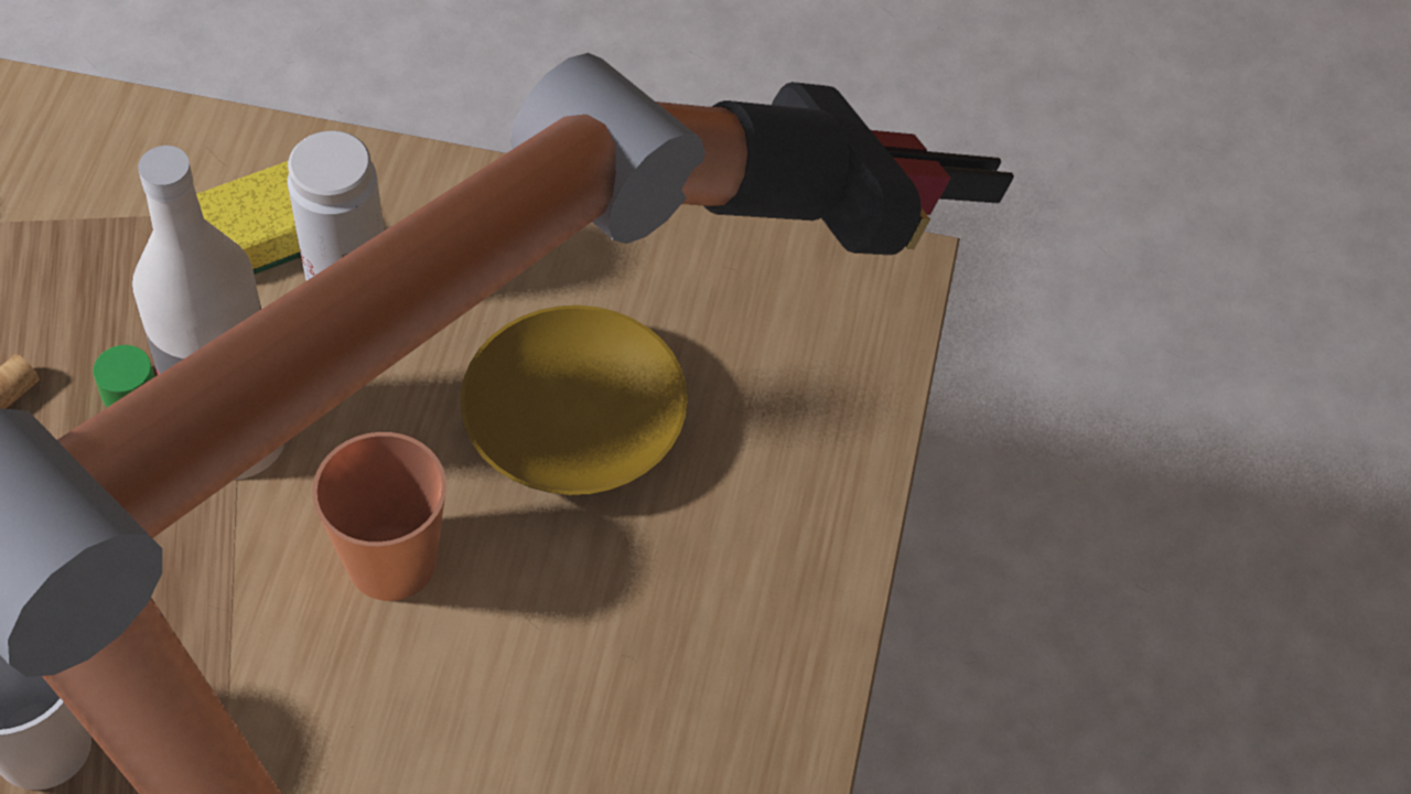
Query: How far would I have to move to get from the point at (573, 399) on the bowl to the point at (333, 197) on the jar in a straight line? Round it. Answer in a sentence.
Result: Measured in 3D, the distance from the point at (573, 399) on the bowl to the point at (333, 197) on the jar is 22 centimeters.
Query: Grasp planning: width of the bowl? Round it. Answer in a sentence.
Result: The width across the bowl works out to 16 centimeters.
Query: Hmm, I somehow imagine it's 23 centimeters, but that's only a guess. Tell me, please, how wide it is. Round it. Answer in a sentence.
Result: Width-wise, the bowl comes in at 16 centimeters.
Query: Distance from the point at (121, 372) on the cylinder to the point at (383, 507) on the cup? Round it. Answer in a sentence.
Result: A string stretched from the point at (383, 507) on the cup to the point at (121, 372) on the cylinder would measure 22 centimeters.
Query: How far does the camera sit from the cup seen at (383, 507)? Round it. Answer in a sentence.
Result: The camera sees the cup seen at (383, 507) at a depth of 160 centimeters.
